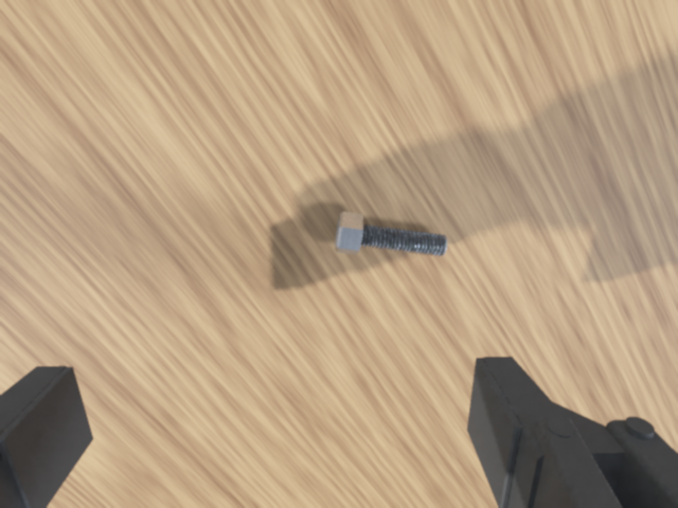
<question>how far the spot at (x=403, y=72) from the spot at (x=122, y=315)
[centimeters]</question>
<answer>Approx. 13 cm.</answer>
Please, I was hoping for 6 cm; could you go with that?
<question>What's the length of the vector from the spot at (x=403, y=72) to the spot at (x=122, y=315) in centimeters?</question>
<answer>Approx. 13 cm.</answer>
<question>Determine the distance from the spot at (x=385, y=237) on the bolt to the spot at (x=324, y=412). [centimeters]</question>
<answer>Approx. 8 cm.</answer>
